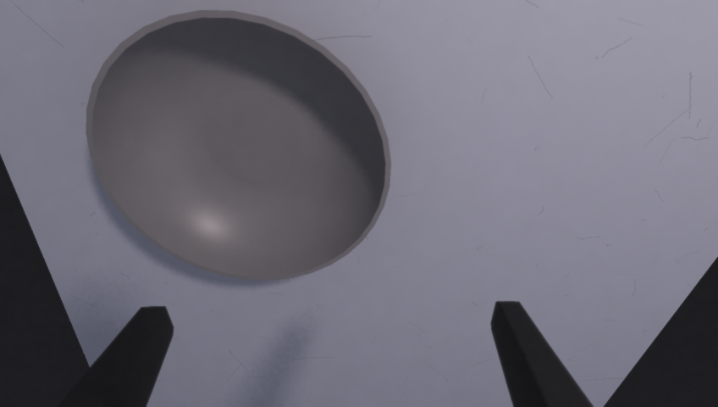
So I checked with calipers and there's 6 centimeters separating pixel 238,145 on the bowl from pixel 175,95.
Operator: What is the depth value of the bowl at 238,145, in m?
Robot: 0.346 m
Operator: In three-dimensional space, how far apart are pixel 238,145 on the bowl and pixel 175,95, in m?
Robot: 0.06 m
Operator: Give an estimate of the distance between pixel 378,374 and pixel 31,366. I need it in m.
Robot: 2.26 m
